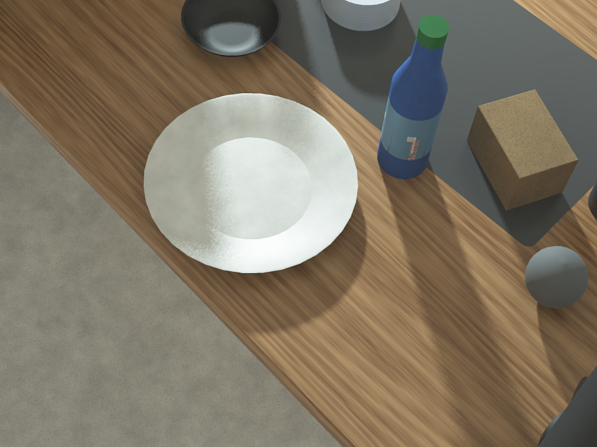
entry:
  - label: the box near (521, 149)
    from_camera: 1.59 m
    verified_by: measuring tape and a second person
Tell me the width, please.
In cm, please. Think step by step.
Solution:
Distance from the camera = 159.0 cm (from the question)
Endpoints: (483, 169), (558, 128)
Size in pixels = √((558 - 483)² + (169 - 128)²) = 85 px
Focal length ≈ 1020 px
Physical size = distance from the camera · size in pixels / focal length = 159.0 · 85 / 1020 = 13.2 cm
